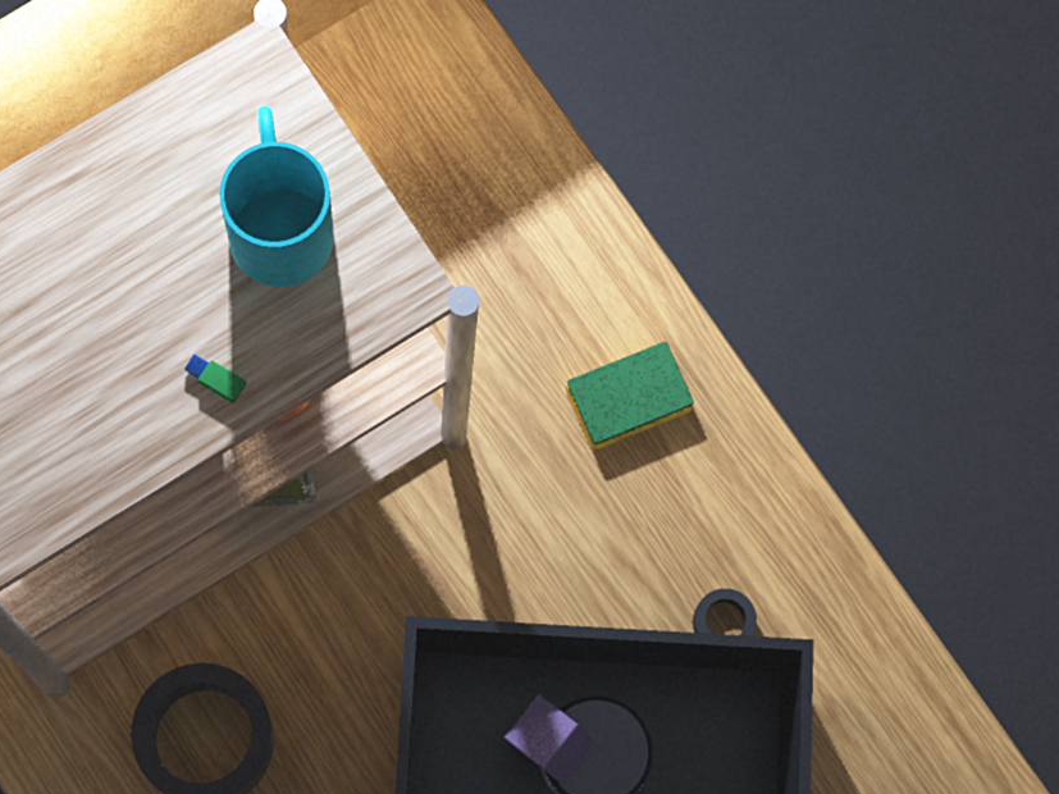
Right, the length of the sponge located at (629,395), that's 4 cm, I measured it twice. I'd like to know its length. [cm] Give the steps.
Physical size = 4.0 cm (as stated)
Answer: 4.0 cm
